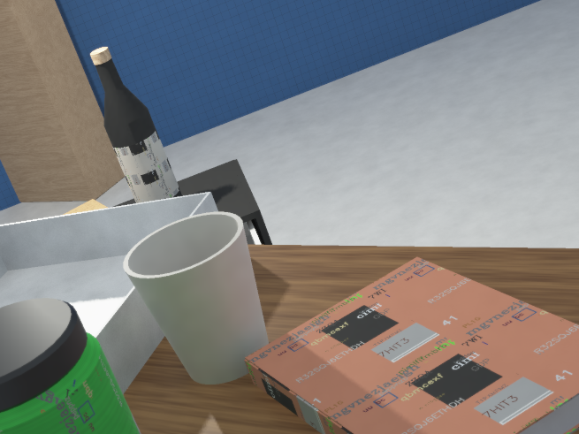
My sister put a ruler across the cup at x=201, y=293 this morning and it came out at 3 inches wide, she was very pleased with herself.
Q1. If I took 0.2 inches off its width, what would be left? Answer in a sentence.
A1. That would be 2.8 inches.

